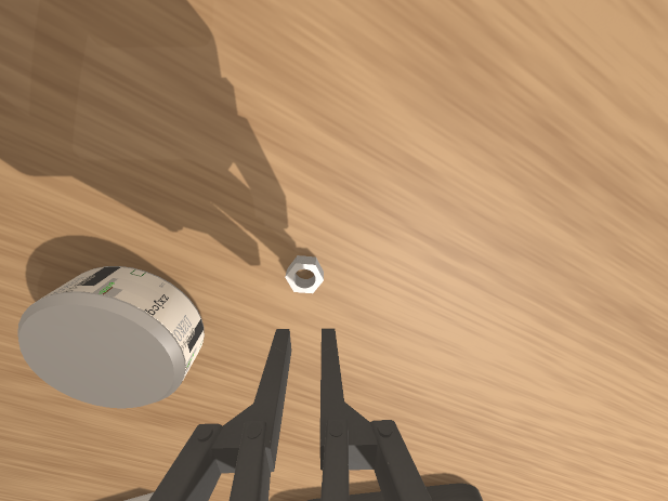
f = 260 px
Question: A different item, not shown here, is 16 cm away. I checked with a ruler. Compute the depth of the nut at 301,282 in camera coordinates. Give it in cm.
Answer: 15.7 cm

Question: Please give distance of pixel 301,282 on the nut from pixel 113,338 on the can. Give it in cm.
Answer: 10 cm

